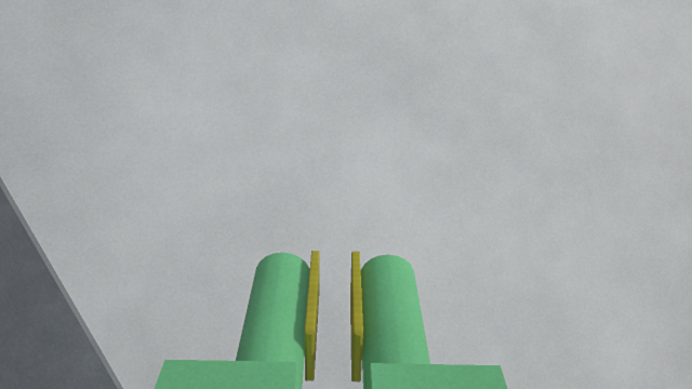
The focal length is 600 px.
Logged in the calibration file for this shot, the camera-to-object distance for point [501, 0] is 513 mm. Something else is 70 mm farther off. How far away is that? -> 583 mm
